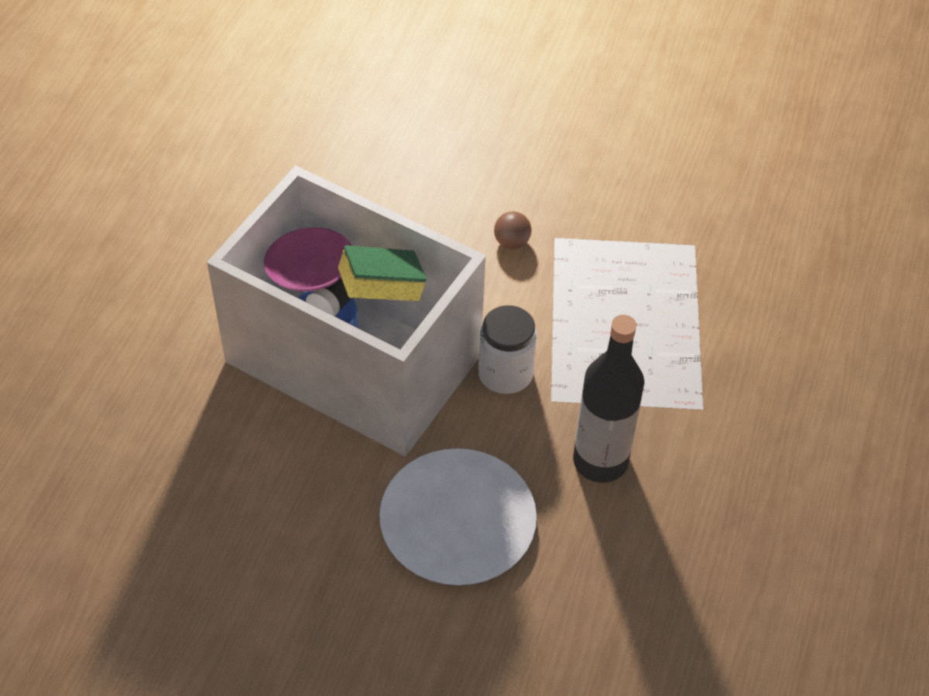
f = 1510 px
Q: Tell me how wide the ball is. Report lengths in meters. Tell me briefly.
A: Somewhere near 0.05 m.
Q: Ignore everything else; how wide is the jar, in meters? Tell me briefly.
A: Approximately 0.08 m.
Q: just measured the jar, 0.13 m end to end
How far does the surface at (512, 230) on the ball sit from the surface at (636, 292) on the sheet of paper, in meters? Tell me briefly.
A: 0.21 m
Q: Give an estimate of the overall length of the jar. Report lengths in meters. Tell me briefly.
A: 0.13 m.
